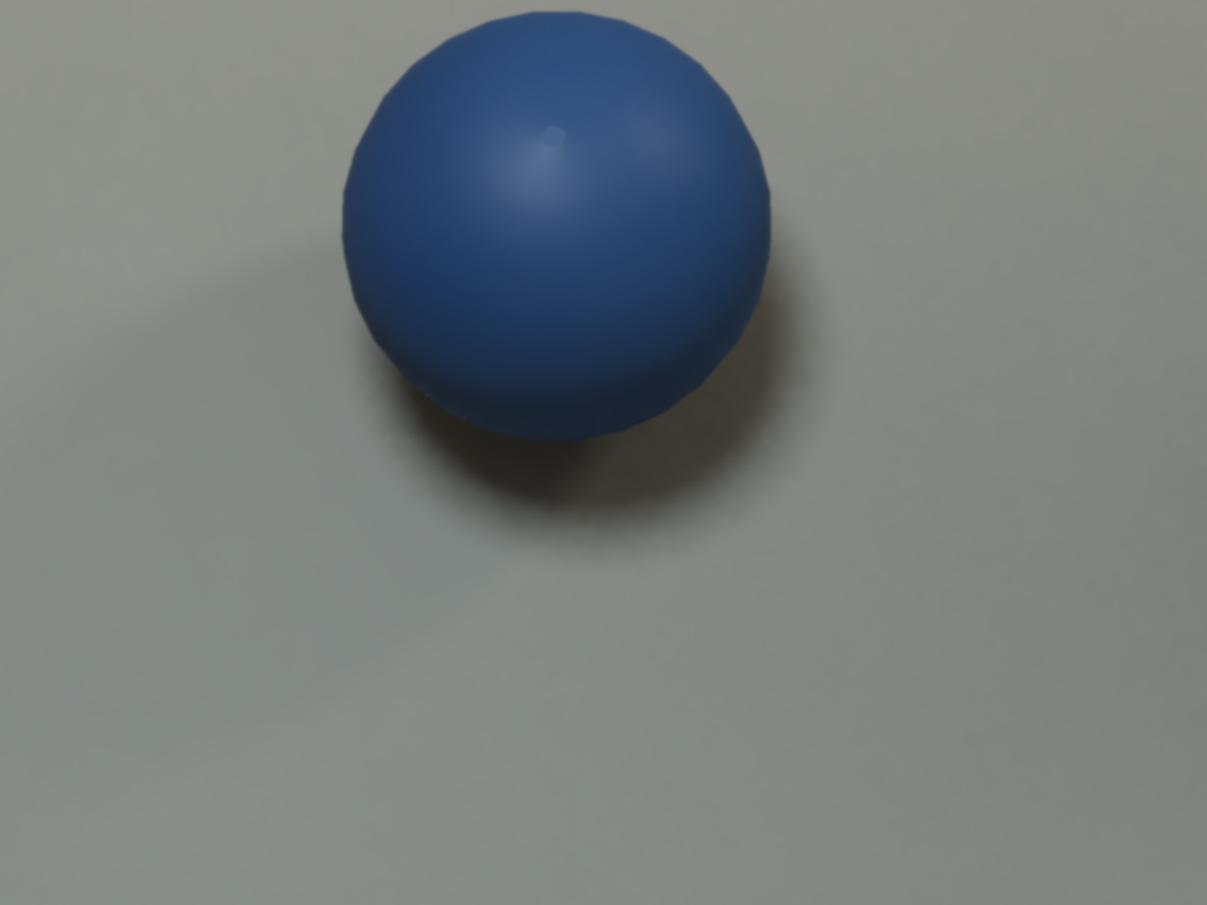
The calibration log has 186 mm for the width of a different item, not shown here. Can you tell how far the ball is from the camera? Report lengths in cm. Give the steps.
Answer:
True size ~ 6.5 cm
Edges: (342, 225), (769, 225)
Size in pixels = 769 - 342 = 427 px
Focal length ~ 4990 px
Distance from the camera = focal length * true size / size in pixels = 4990 * 6.5 / 427 = 76.0 cm
